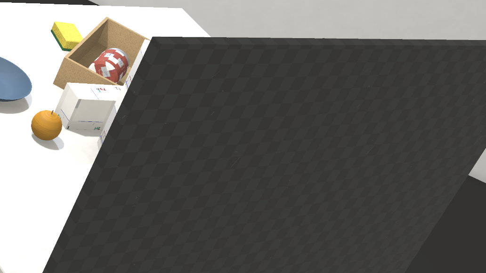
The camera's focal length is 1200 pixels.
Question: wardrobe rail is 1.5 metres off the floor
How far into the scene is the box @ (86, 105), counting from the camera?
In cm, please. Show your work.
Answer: True span ≈ 12.0 cm
Edge pixels: (57, 105), (112, 108)
Span in the image = √((112 - 57)² + (108 - 105)²) = 55 px
Depth = focal length · true span / span in the image = 1200 · 12.0 / 55 = 261.8 cm
